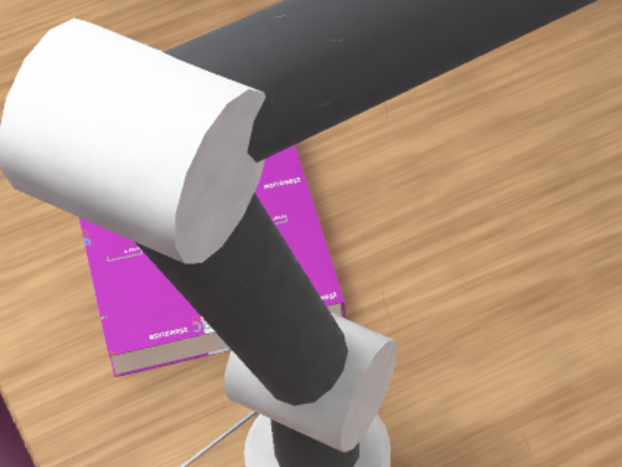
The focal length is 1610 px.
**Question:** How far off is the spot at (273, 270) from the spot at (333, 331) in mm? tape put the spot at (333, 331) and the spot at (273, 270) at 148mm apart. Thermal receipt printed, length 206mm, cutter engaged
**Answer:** 148mm

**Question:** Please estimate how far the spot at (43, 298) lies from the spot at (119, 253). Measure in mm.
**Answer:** 68mm

